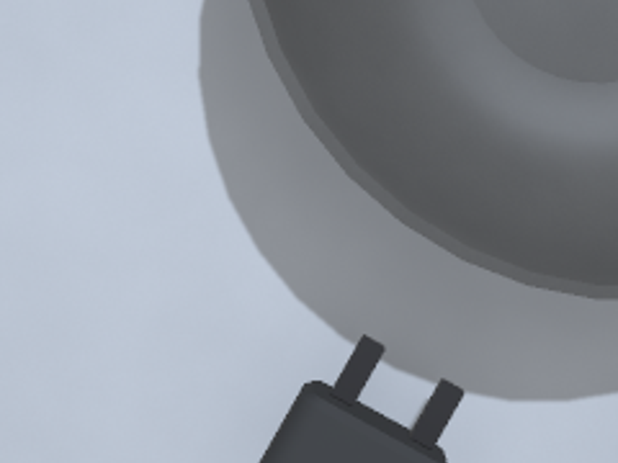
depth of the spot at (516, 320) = 10.2 inches
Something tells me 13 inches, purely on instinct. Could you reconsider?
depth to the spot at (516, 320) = 10.2 inches
